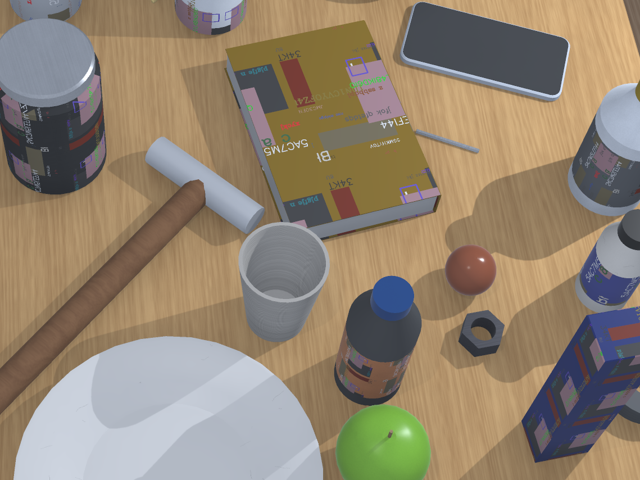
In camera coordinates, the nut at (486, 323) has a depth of 1.09 m.
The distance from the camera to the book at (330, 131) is 1.14 m.
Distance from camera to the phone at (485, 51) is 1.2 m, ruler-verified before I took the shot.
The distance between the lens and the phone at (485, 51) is 1.2 m.
